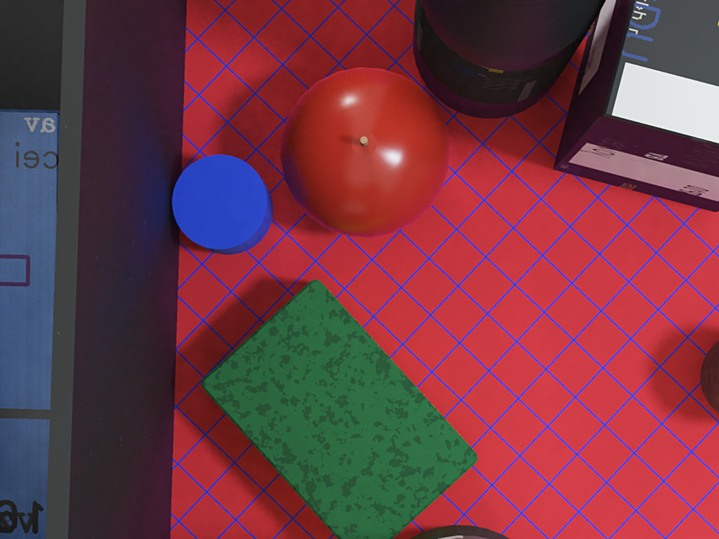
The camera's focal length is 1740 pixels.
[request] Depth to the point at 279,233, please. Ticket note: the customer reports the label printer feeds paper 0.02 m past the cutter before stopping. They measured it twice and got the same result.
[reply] ~0.674 m
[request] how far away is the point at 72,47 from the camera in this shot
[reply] ~0.457 m
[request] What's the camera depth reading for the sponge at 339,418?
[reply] ~0.638 m
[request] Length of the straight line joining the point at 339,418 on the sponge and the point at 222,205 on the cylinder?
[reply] ~0.089 m
